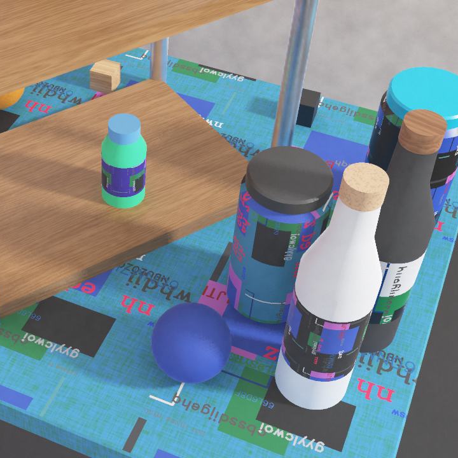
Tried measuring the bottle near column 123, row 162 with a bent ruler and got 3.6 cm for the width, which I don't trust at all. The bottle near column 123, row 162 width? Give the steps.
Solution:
Depth ≈ 85.7 cm
Edge pixels: (101, 160), (145, 160)
Size in pixels = 145 − 101 = 44 px
Focal length ≈ 910 px
Real size = depth × size in pixels / focal length = 85.7 × 44 / 910 = 4.1 cm
